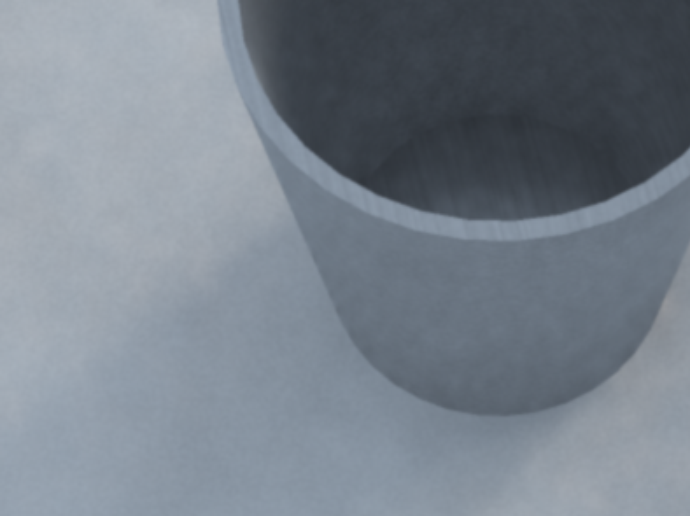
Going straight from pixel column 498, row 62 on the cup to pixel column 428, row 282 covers 3 inches.
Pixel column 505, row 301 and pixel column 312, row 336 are 3 inches apart.
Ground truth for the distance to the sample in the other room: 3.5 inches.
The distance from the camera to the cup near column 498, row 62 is 23 inches.
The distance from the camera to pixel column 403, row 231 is 19 inches.
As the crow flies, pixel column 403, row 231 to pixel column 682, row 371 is 4 inches.
